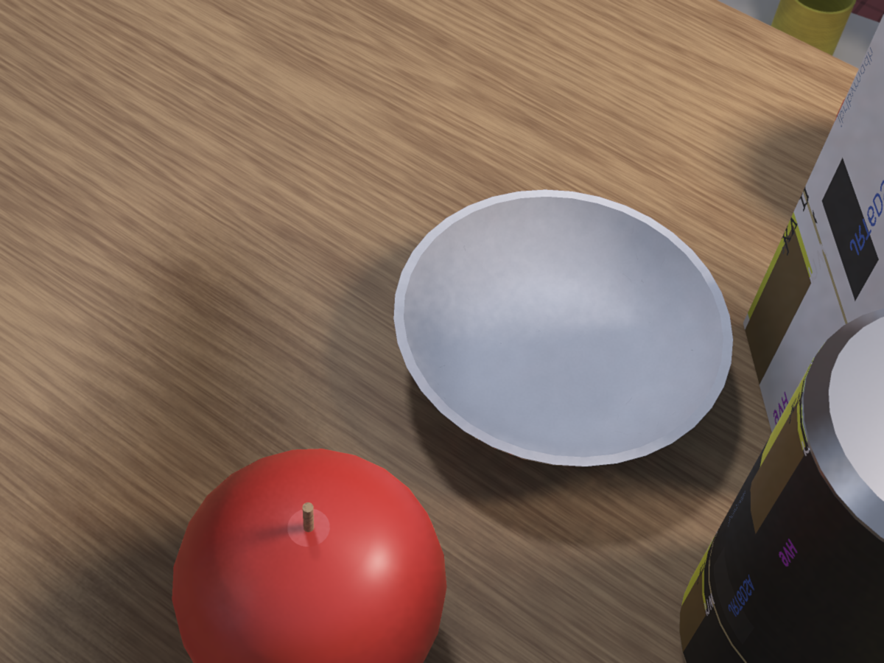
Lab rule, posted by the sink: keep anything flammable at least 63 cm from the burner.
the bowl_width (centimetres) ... 10.4
